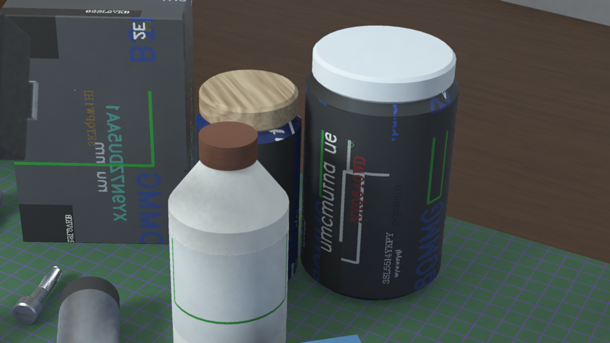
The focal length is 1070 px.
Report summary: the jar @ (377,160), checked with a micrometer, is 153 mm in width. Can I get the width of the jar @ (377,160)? 153 mm
